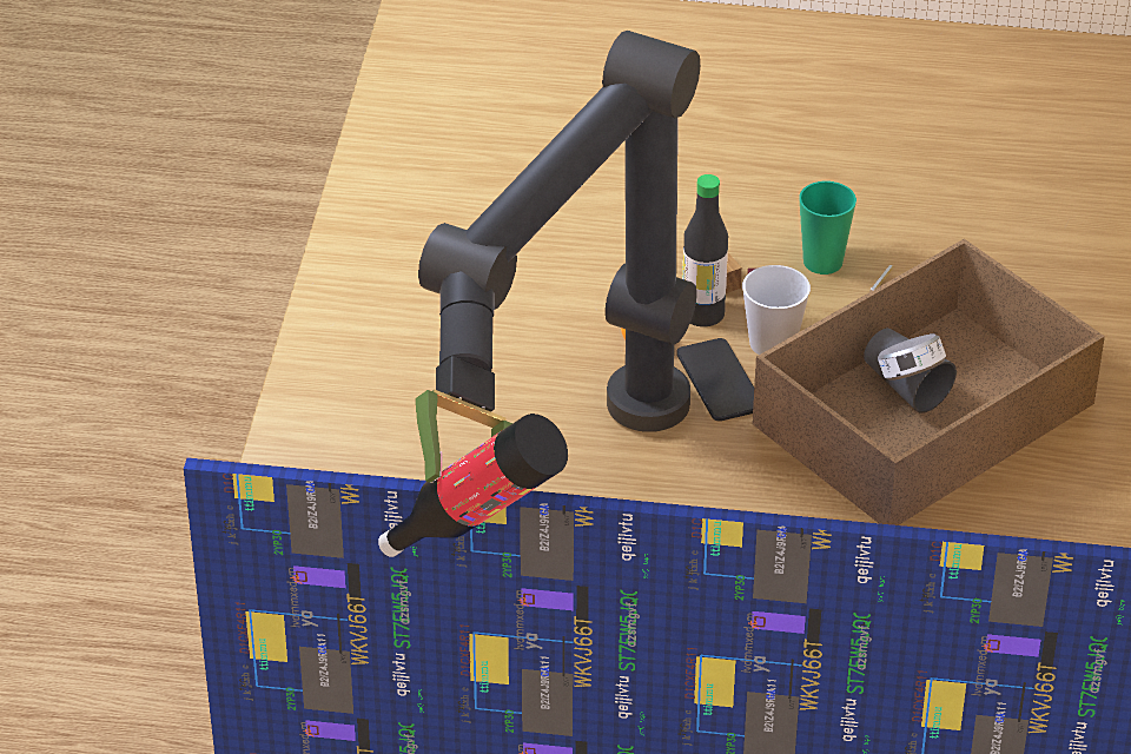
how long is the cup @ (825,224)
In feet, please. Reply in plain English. Around 0.4 ft, longest side.
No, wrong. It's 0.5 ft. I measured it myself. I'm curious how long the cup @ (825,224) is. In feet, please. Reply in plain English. 0.5 ft end to end.
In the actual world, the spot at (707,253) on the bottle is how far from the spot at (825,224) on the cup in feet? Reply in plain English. I get 0.8 ft.
